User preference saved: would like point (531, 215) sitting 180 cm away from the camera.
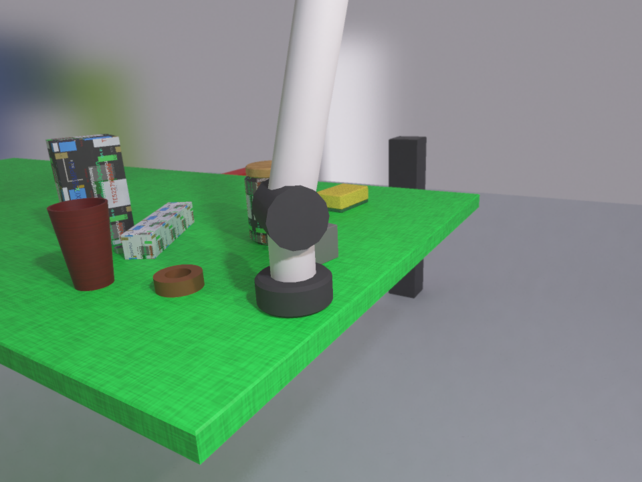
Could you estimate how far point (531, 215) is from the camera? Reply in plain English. Estimated at 401.1 cm.
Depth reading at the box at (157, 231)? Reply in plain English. 71.3 cm.
